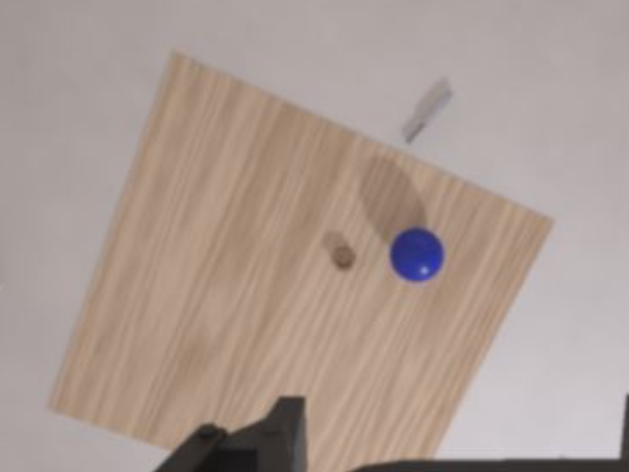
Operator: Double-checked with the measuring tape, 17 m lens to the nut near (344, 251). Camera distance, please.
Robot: I think there's been a mix-up: it looks like 17.4 inches, not 17 m.
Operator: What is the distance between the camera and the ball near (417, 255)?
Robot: 16.1 inches
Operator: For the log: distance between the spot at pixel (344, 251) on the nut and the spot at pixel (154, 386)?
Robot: 7.2 inches
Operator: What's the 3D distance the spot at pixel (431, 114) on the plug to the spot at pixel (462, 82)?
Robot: 1.3 inches
